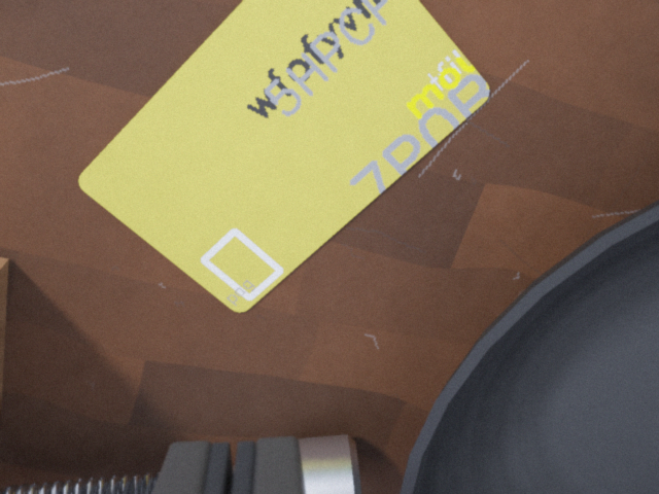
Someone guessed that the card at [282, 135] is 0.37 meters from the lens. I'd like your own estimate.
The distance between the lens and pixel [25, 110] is 0.147 meters.
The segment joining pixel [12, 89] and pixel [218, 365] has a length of 0.088 meters.
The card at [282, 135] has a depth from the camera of 0.152 meters.
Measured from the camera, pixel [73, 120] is 0.149 meters away.
